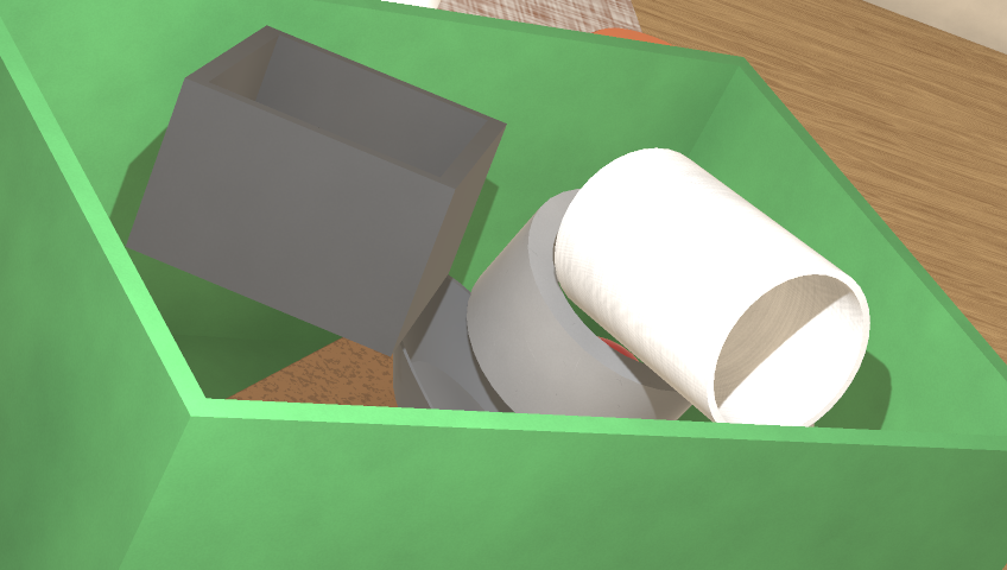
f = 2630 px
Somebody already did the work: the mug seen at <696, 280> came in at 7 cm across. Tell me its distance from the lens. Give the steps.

True size = 7.0 cm (your figure)
Edges: (653, 371), (766, 216)
Size in the image = √((766 − 653)² + (371 − 216)²) = 192 px
Depth = focal length × true size ÷ size in the image = 2630 × 7.0 ÷ 192 = 95.9 cm
